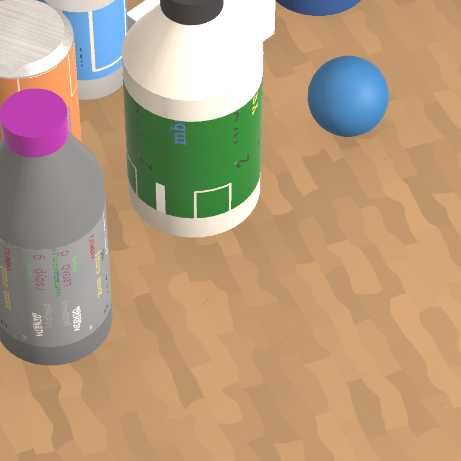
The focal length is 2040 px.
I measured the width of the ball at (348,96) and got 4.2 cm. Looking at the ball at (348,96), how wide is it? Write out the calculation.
Physical size ≈ 4.2 cm, as given
There's nothing to calculate: the width is 4.2 cm.
